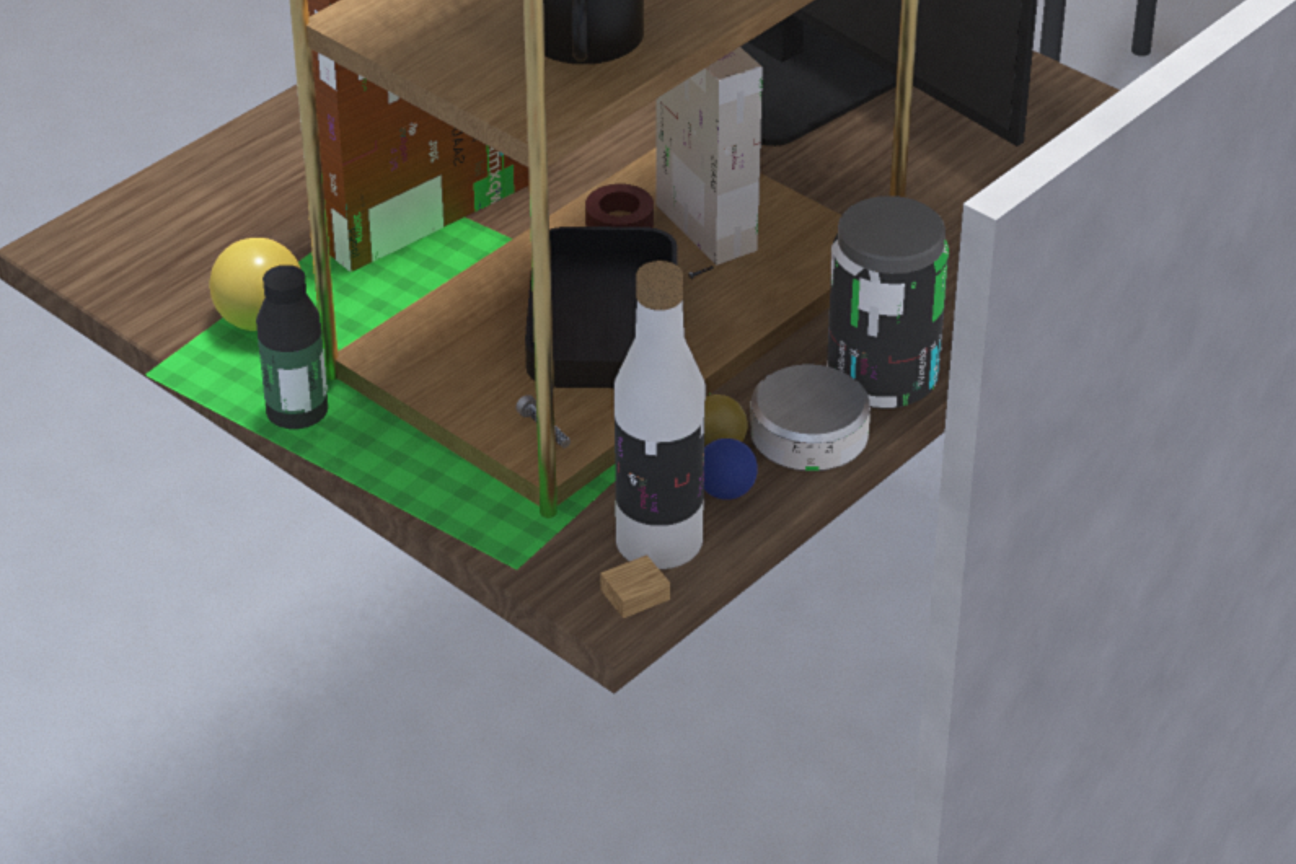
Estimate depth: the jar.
2 m.
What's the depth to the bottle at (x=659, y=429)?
1.86 m.
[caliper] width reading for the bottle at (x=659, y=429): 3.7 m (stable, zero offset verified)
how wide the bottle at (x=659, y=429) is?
3.7 m can't be right. It looks like about 0.06 m.
